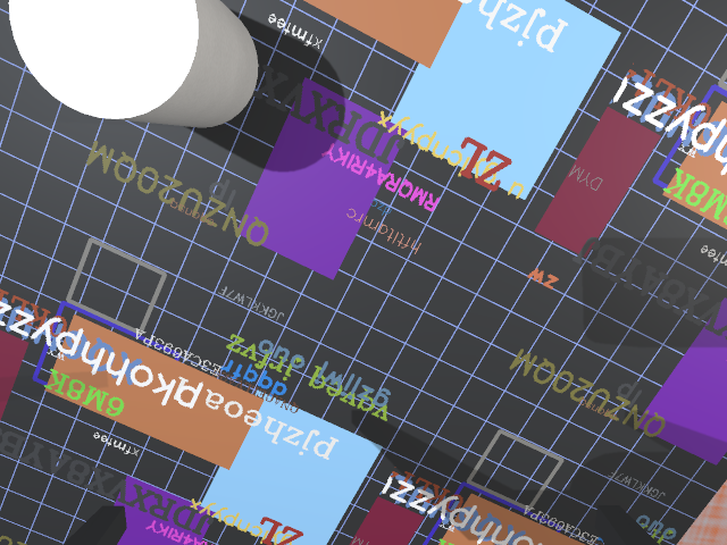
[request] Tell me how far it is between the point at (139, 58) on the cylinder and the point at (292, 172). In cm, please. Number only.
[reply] 6.6
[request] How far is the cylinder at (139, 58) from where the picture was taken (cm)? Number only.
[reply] 10.2
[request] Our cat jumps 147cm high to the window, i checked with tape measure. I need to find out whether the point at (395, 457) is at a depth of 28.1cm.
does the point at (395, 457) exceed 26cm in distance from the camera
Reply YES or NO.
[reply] NO.
